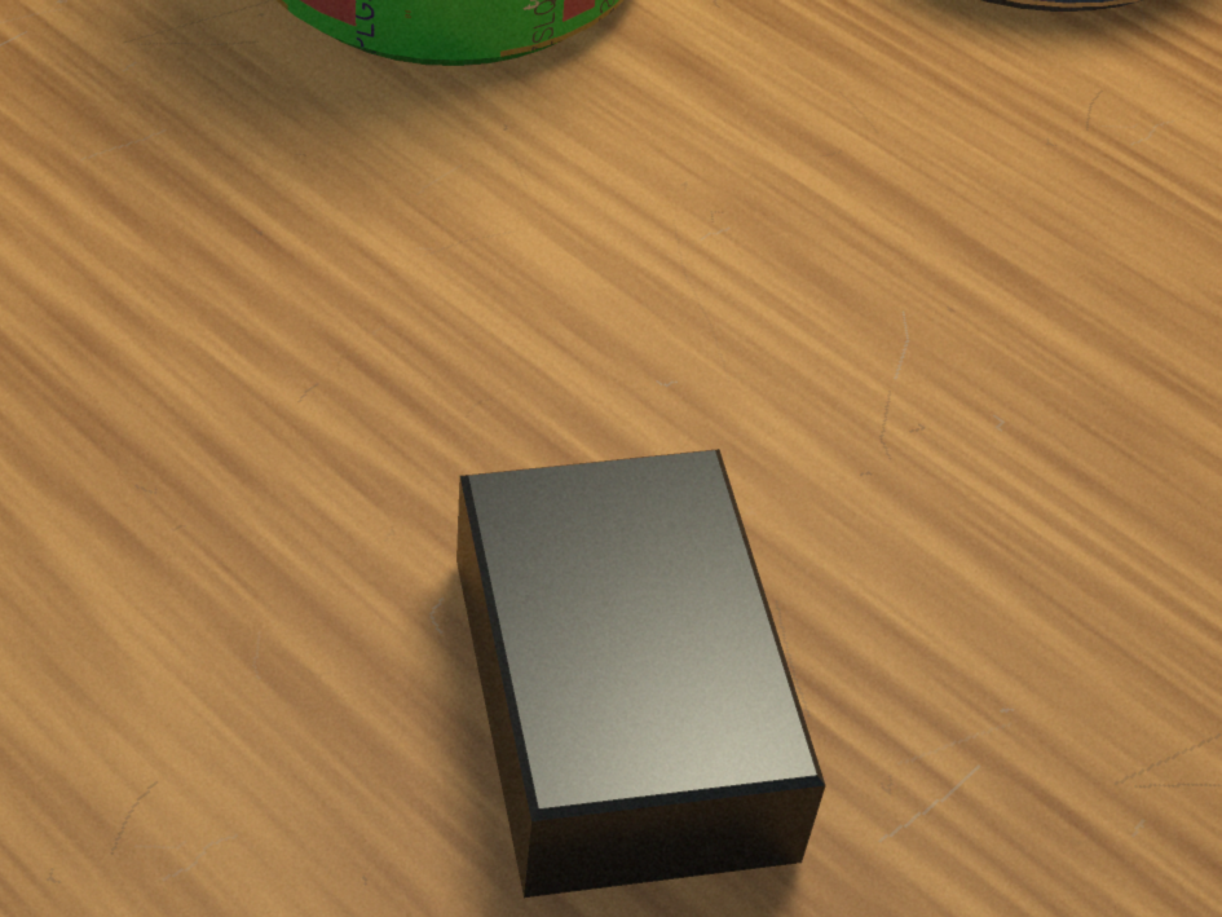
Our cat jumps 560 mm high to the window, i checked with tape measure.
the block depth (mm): 271
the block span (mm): 61
